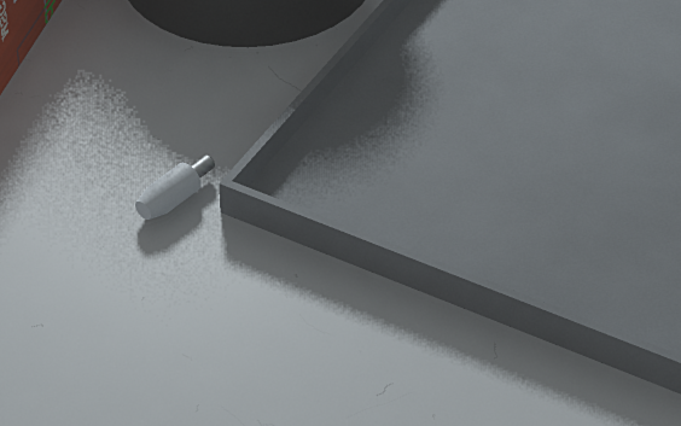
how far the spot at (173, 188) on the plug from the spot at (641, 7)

8.1 in

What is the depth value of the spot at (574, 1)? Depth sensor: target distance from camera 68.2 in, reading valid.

68.2 in

